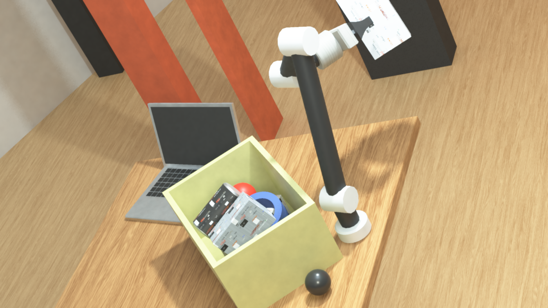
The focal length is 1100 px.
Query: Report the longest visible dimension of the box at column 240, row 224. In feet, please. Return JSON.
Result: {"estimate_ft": 0.4}
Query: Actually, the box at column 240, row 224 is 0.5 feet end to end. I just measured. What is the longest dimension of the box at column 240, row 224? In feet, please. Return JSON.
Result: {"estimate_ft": 0.5}
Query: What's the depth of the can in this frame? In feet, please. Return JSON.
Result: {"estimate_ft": 9.4}
